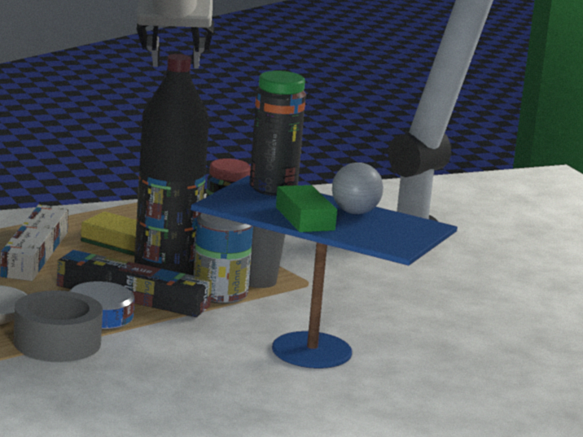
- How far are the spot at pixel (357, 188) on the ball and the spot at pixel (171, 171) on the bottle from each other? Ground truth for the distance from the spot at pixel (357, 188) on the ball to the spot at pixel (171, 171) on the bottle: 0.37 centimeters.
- That 0.37 centimeters doesn't fit this picture. I'd estimate 29 centimeters.
